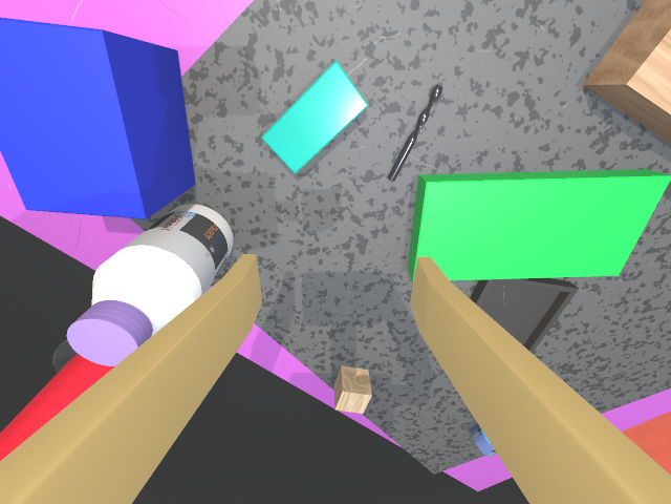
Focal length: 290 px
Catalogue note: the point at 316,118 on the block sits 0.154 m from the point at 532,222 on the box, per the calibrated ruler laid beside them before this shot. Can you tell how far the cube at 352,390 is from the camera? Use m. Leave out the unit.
0.261

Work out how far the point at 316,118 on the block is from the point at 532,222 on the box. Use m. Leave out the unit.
0.154

